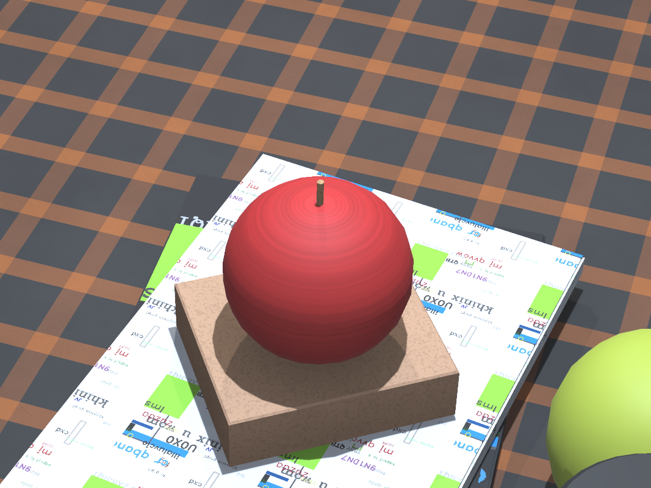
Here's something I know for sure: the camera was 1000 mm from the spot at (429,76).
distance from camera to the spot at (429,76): 1000 mm.
